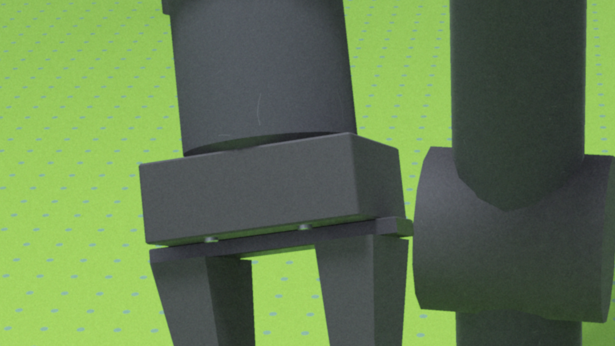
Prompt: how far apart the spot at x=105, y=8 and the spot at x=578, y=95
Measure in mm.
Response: Around 1109 mm.

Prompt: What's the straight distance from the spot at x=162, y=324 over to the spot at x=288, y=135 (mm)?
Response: Around 722 mm.

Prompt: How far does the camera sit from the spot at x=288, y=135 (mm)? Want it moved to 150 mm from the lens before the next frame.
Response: Around 545 mm.

